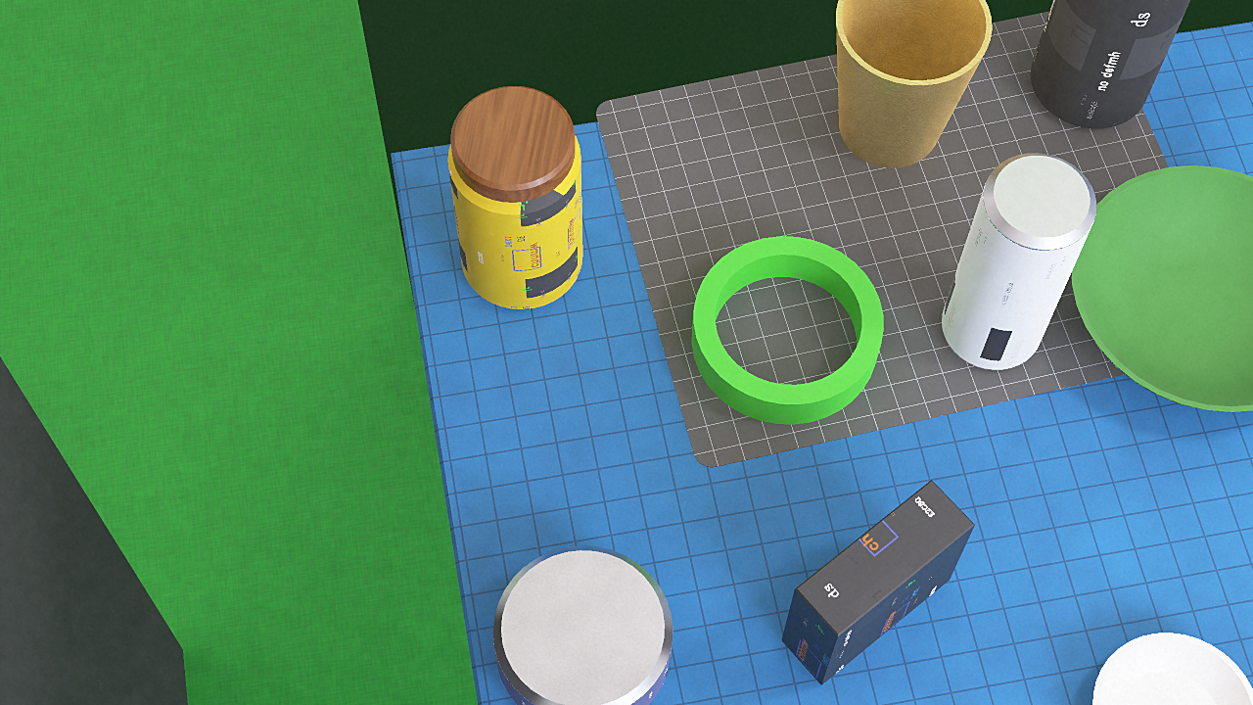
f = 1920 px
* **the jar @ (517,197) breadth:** 6.2 cm
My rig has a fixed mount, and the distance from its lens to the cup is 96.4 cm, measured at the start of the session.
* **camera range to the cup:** 96.4 cm
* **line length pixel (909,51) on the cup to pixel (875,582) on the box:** 30.1 cm
